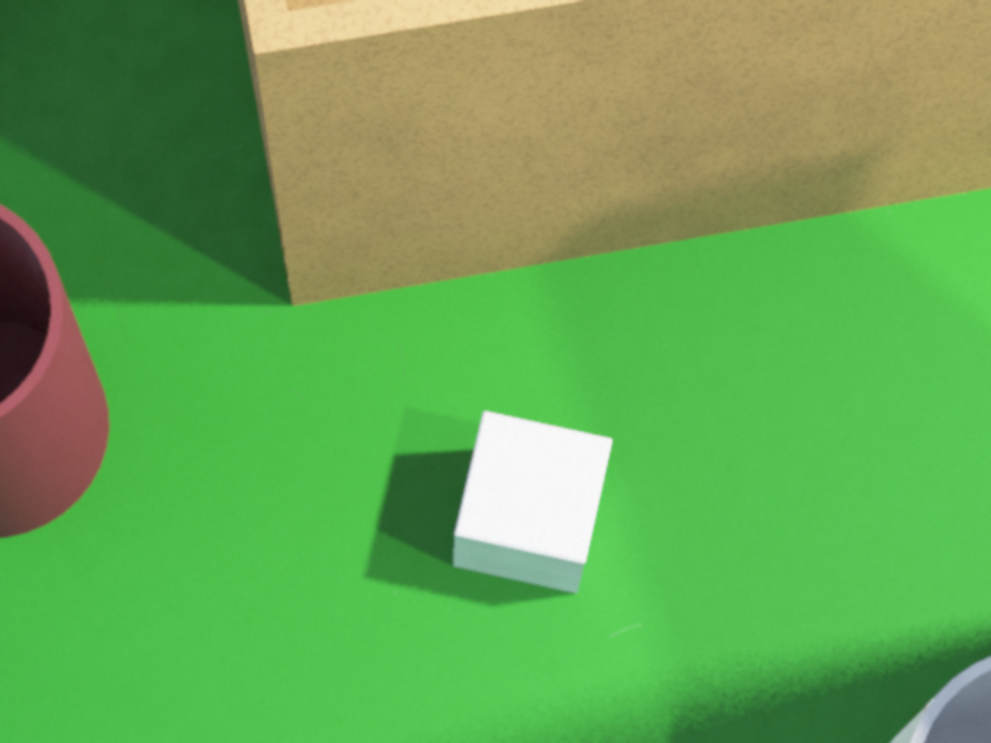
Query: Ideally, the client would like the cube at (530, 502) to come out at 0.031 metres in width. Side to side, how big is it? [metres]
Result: 0.036 metres
